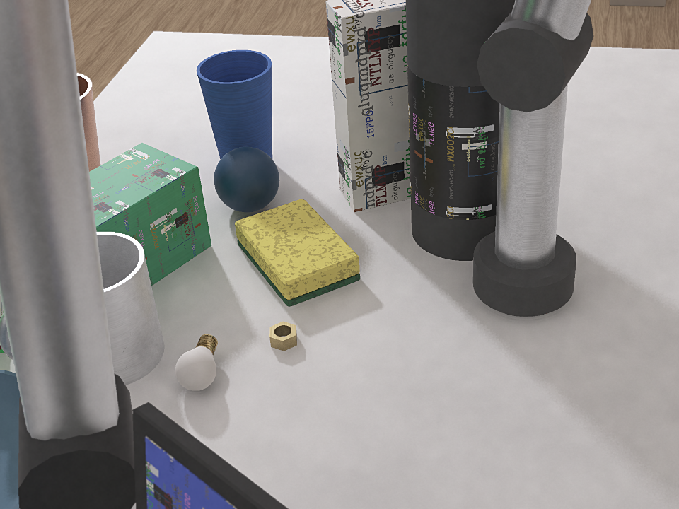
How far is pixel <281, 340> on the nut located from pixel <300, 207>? I'd say 6 in.
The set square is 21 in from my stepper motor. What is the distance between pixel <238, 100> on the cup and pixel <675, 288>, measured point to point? Just about 15.3 in.
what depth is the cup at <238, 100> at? The camera is 34.3 in from the cup at <238, 100>.
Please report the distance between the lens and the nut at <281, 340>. Around 28.9 in.
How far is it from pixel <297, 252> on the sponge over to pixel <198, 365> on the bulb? Around 5.6 in.
